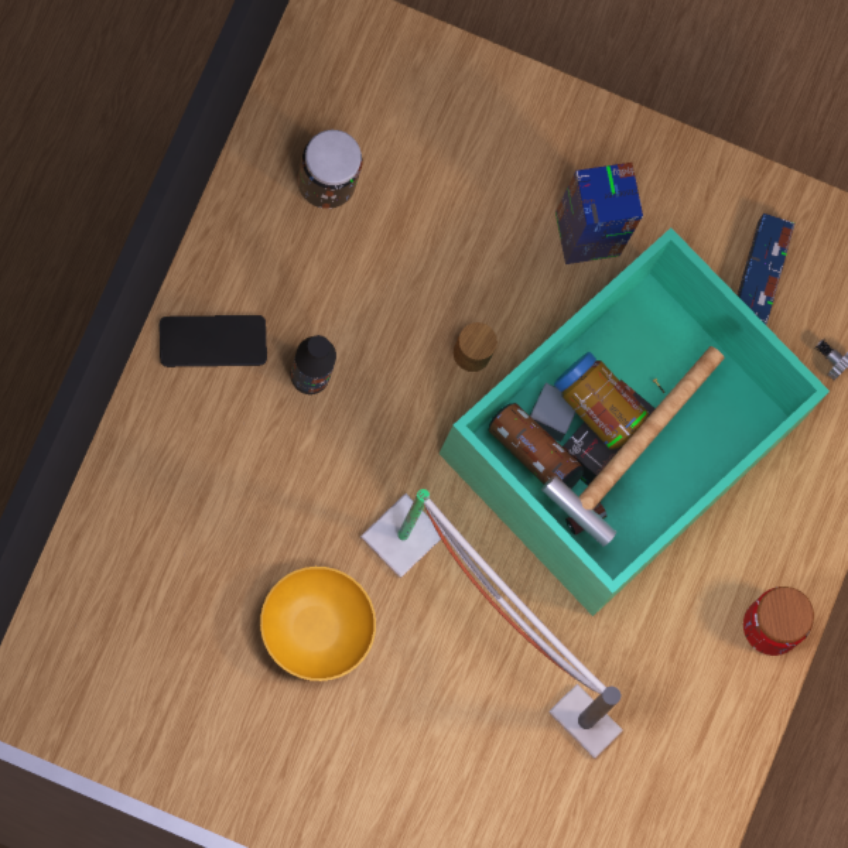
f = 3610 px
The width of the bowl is 0.5 feet.
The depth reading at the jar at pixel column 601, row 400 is 15.5 feet.
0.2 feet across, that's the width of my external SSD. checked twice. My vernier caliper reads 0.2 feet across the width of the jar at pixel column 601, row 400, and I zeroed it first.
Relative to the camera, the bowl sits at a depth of 14.3 feet.
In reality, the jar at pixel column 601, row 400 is 0.2 feet wide.
